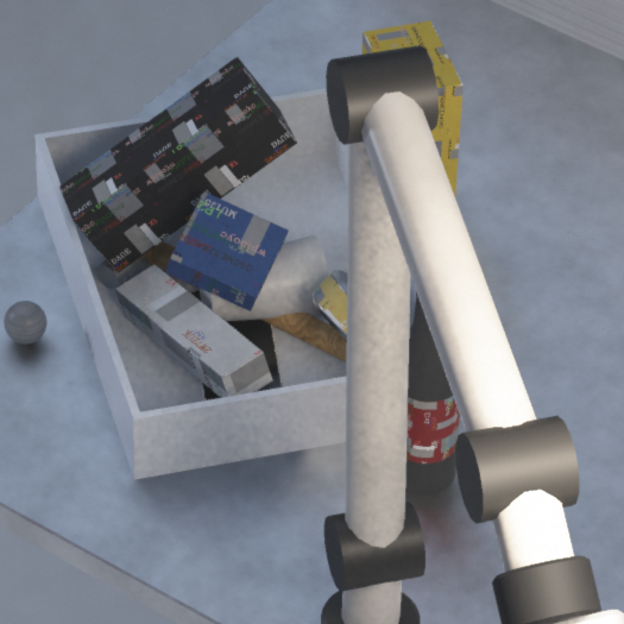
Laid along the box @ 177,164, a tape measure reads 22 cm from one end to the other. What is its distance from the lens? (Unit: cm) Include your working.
Physical size ~ 22.0 cm (as stated)
Edges: (83, 233), (269, 97)
Size in pixels = sqrt((269 - 83)**2 + (233 - 97)**2) = 230 px
Focal length ~ 3650 px
Depth = focal length * physical size / size in pixels = 3650 * 22.0 / 230 = 349.1 cm
